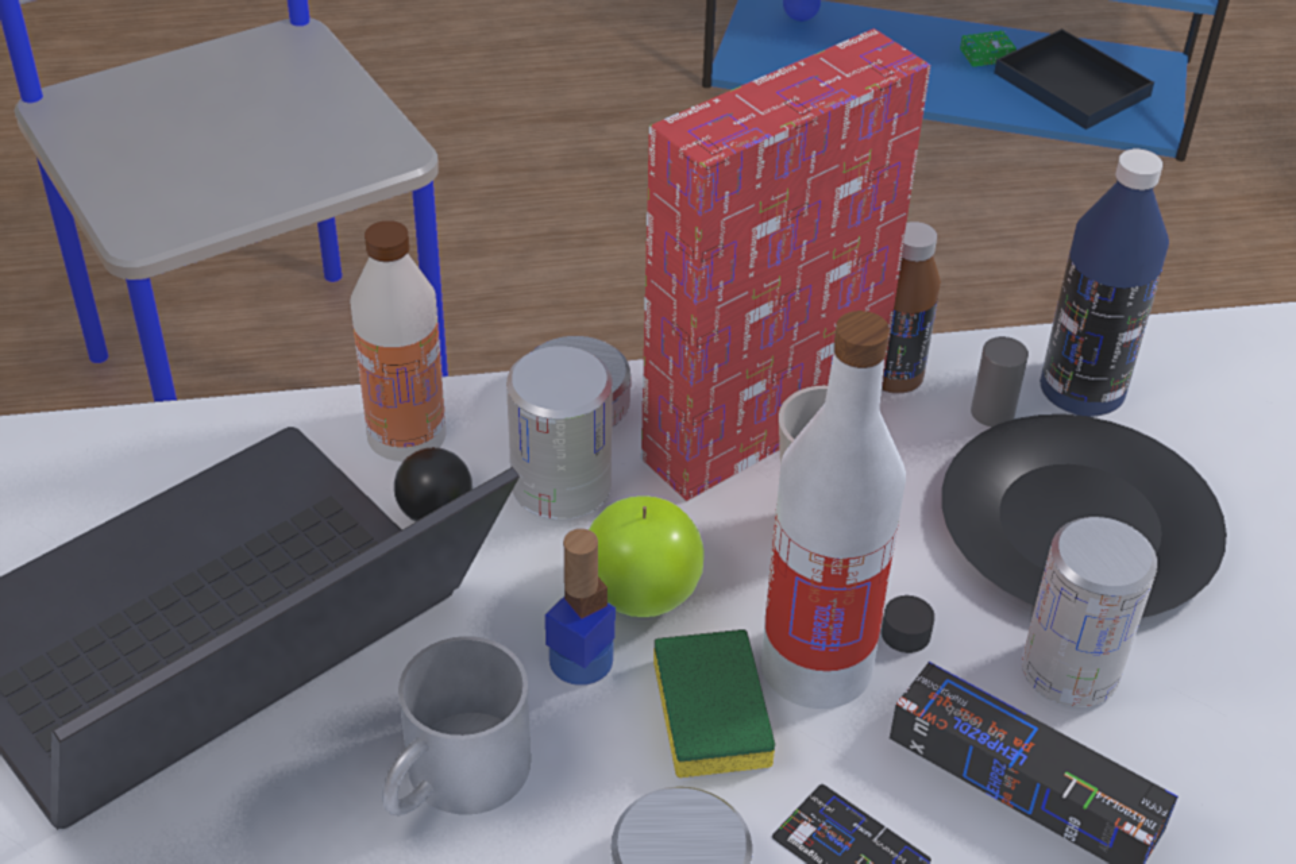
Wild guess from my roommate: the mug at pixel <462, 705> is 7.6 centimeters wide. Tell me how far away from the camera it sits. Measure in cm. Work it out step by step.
True span ~ 7.6 cm
Edge pixels: (402, 725), (528, 725)
Span in pixels = 528 - 402 = 126 px
Focal length ~ 1810 px
Depth = focal length * true span / span in pixels = 1810 * 7.6 / 126 = 109.2 cm
